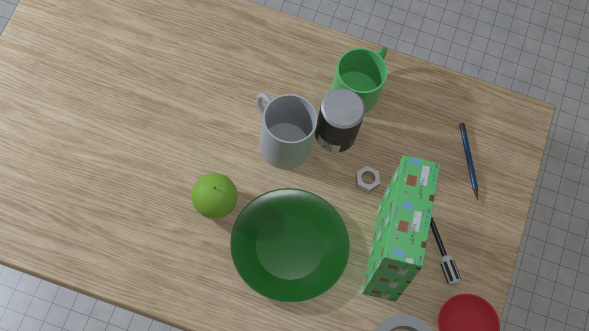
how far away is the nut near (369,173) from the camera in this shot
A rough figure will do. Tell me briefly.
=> Depth: 1.6 m.
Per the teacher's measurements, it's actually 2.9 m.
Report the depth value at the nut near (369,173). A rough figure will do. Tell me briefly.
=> 2.9 m from the camera.
